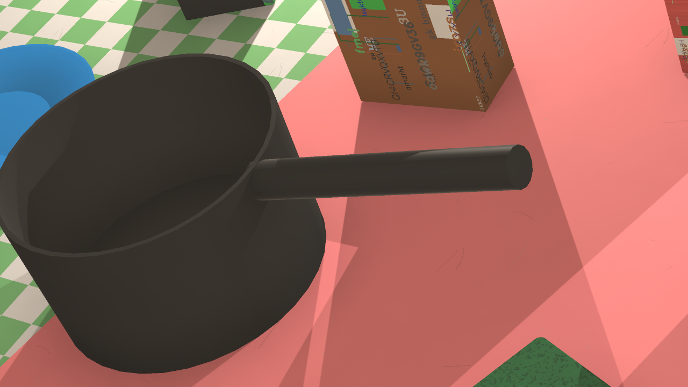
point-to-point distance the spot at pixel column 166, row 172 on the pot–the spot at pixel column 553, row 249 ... 26.7cm
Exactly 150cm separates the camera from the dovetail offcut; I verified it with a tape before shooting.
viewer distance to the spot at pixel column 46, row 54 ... 131cm
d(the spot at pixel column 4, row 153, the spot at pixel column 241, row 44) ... 17.5cm
